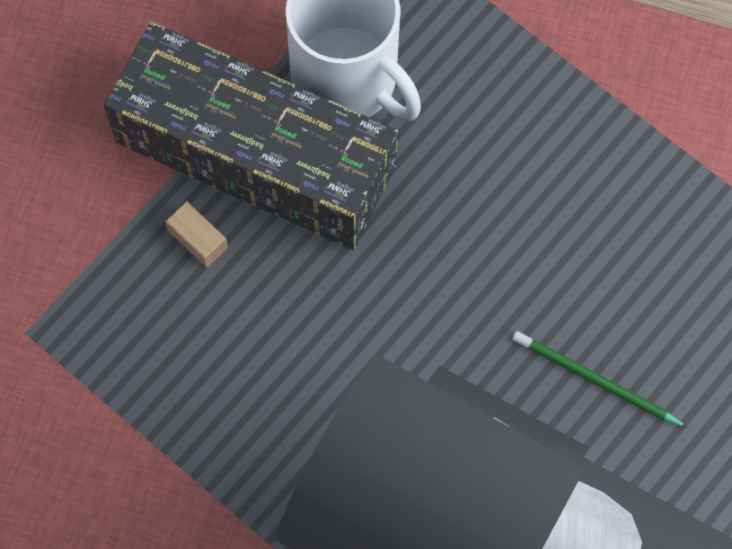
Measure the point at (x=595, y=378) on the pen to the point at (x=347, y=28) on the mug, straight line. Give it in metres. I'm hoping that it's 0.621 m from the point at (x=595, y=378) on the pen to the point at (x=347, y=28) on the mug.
roughly 0.321 m

